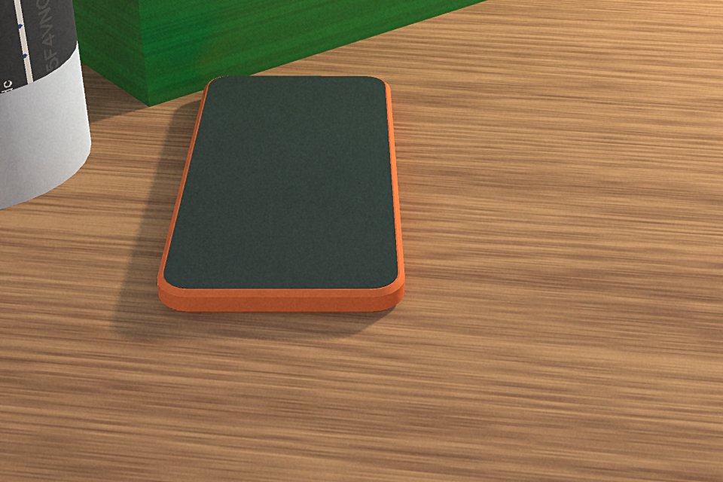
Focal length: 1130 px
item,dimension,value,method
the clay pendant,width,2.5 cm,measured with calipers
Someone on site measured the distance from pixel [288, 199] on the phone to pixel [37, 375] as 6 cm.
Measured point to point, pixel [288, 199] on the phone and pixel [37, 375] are 6 cm apart.
